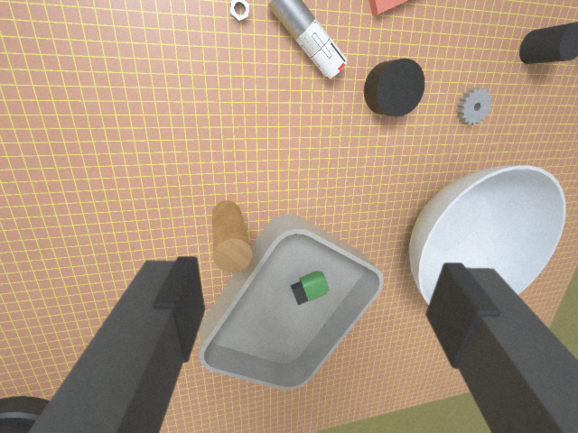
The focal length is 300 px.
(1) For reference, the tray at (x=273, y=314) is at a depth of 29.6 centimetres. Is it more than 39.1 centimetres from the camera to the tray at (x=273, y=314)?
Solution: Nope
